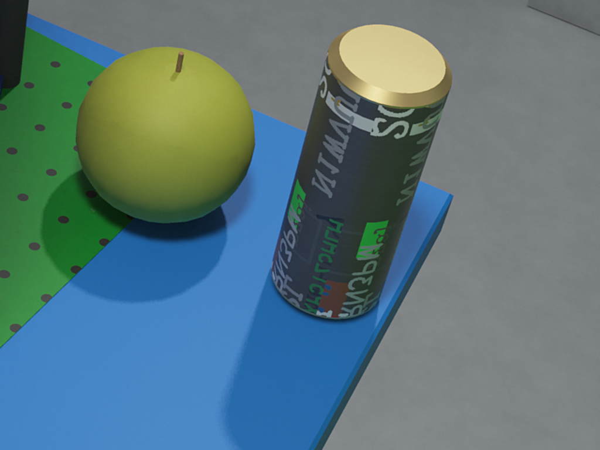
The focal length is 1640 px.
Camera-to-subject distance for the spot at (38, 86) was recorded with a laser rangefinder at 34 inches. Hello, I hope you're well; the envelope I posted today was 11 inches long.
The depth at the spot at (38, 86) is 34 inches.
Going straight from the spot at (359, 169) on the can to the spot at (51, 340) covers 6.3 inches.
